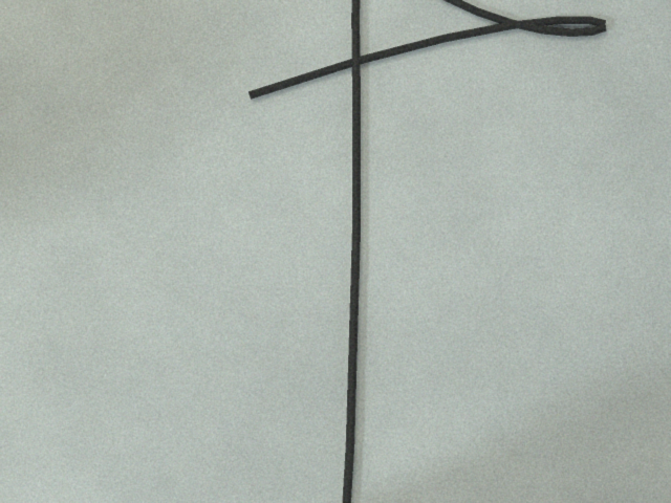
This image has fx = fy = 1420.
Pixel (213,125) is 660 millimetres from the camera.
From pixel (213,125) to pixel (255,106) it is 22 millimetres.
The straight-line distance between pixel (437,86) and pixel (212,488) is 214 millimetres.
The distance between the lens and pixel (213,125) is 660 millimetres.
